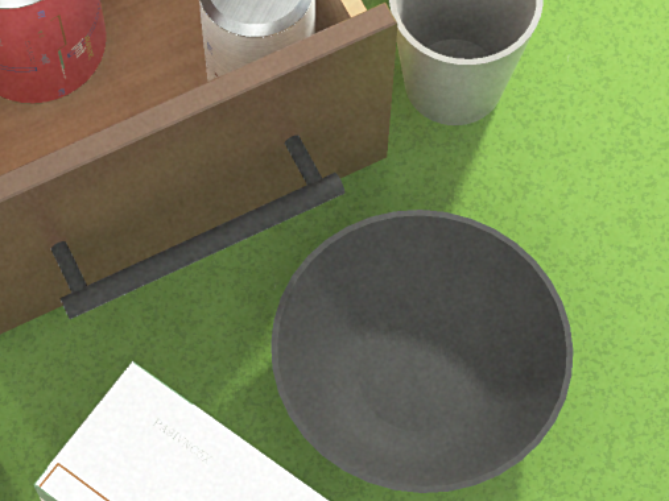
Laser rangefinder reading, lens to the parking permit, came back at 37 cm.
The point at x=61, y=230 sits 91.4 cm from the camera.
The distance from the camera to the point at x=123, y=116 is 103.2 cm.
